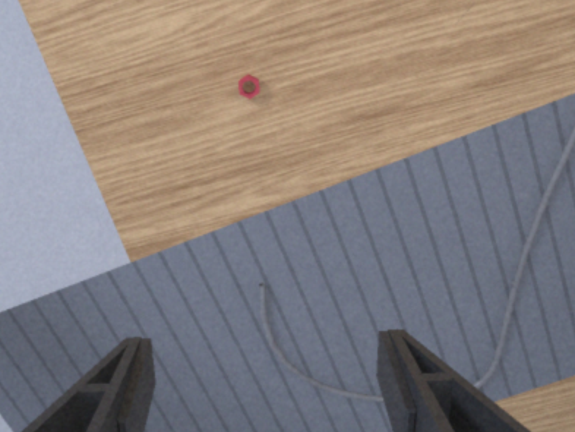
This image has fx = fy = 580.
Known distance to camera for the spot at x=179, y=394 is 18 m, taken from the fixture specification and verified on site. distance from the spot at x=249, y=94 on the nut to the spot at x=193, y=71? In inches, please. Roughly 1.5 in
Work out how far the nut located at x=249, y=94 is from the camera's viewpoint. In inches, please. Roughly 14.1 in
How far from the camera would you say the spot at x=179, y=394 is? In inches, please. About 18 in, going by the photo. Is 18 m a typo?
